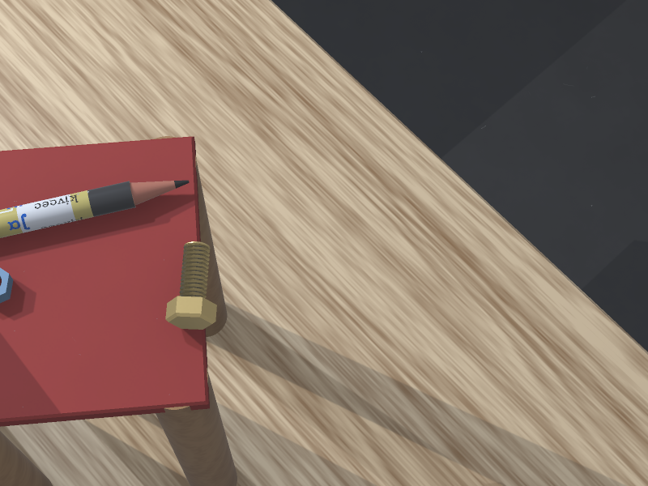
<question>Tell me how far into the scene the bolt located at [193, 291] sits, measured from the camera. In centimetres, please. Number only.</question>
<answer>42.2</answer>
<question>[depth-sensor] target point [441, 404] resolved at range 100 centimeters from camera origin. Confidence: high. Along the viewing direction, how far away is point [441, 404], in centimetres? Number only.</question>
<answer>100</answer>
